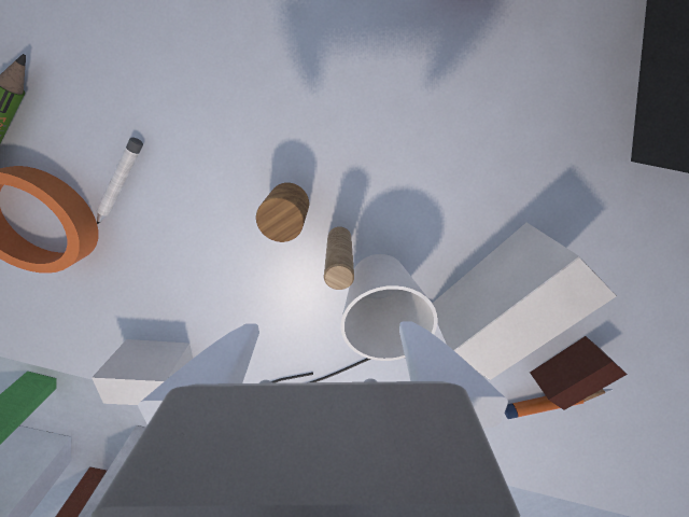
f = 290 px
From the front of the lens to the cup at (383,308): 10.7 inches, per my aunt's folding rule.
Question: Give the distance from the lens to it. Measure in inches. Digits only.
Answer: 10.7

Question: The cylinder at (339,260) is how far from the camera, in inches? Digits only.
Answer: 7.7

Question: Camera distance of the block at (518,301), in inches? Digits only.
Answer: 8.3

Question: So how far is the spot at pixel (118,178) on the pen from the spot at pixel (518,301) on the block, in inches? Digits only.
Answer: 12.3

